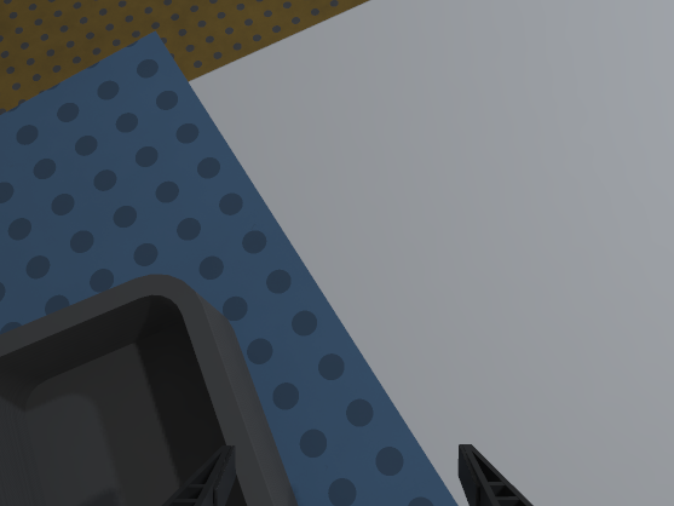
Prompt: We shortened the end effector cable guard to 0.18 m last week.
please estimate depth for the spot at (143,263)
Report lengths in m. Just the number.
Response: 0.289

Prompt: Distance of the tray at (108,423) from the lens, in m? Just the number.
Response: 0.264

